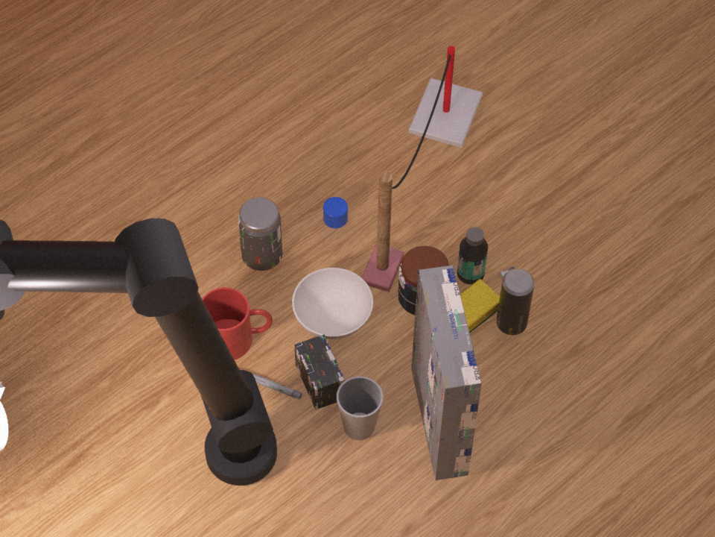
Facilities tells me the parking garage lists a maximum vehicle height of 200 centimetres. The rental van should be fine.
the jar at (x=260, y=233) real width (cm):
7
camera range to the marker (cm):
269
